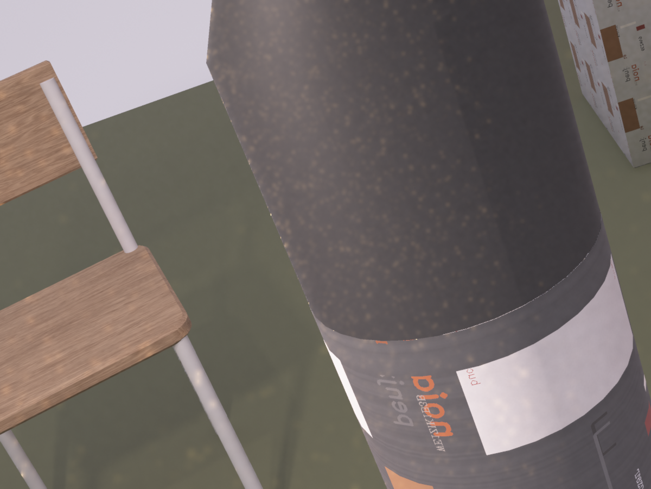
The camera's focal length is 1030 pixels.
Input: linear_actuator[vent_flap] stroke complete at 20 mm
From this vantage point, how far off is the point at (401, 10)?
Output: That's 229 mm.
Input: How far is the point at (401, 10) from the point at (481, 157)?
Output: About 40 mm, straight-line.
